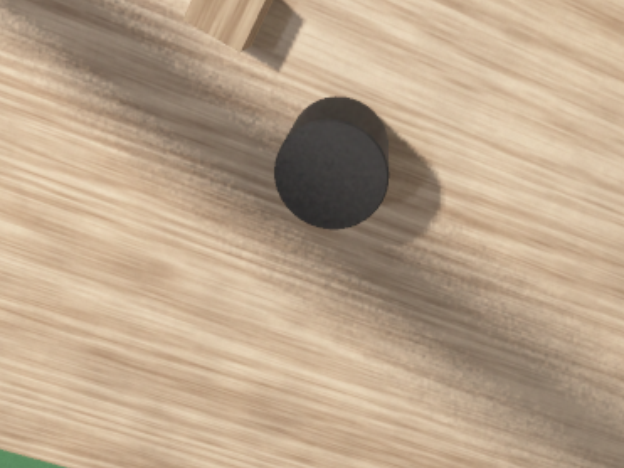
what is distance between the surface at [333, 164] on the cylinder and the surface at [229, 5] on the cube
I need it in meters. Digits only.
0.1
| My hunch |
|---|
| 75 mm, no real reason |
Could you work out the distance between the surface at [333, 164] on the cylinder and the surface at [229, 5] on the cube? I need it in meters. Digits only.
0.1
